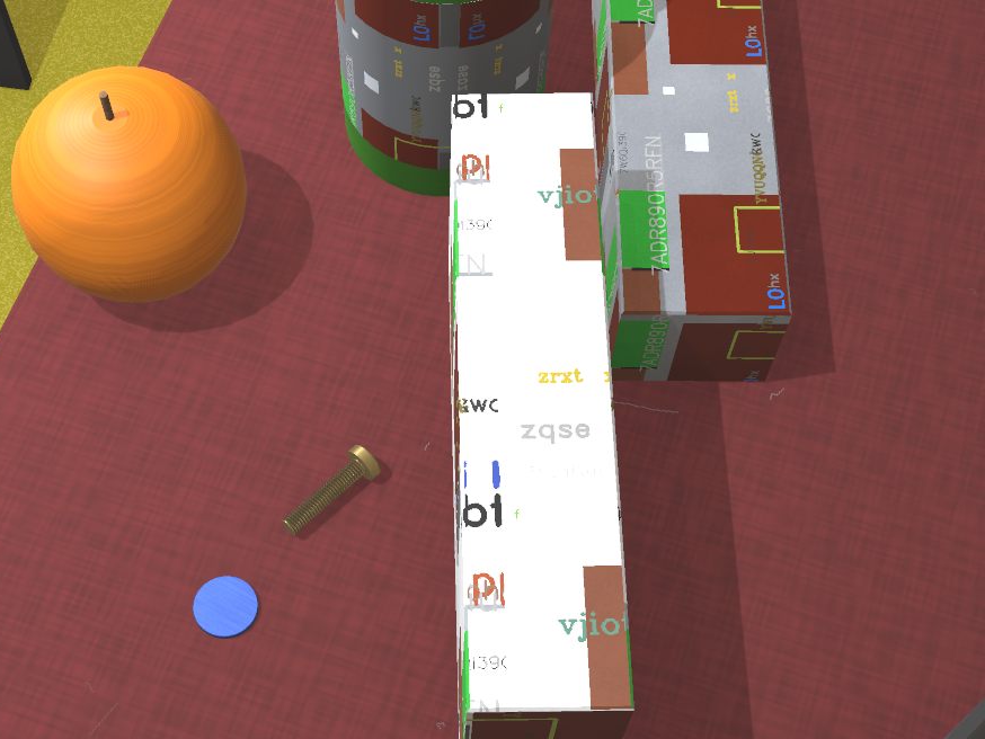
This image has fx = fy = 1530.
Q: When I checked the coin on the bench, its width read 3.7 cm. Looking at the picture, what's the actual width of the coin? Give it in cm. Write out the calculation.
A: Physical size ~ 3.7 cm (from the question)
Answer: 3.7 cm
